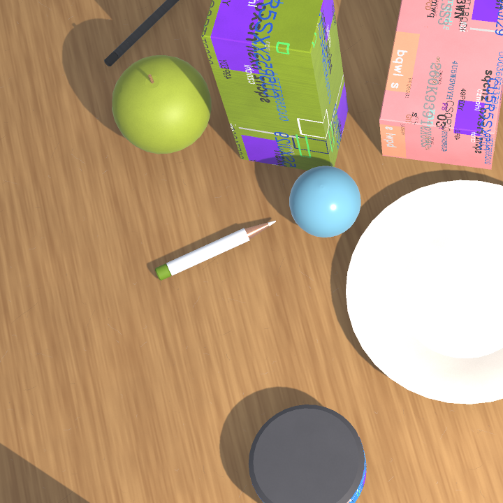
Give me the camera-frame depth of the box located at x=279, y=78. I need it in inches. 35.7 in
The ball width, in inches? 2.2 in
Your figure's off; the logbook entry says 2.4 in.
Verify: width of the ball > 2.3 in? yes
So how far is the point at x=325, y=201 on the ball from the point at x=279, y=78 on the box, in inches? 4.9 in
